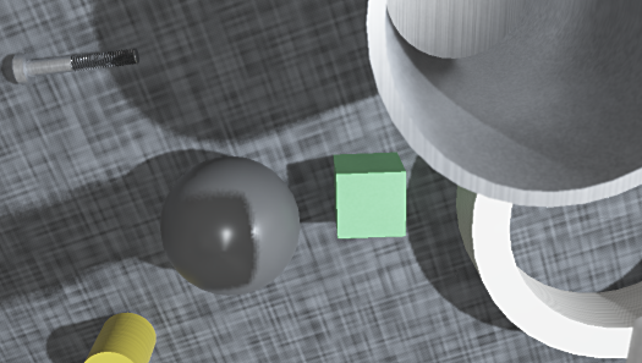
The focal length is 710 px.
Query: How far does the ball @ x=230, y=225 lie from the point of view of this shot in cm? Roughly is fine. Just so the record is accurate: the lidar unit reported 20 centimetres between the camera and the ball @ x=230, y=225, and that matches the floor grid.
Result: 20 centimetres
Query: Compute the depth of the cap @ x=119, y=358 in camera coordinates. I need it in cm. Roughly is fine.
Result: 23 centimetres
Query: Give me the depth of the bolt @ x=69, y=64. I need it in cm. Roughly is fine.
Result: 22 centimetres
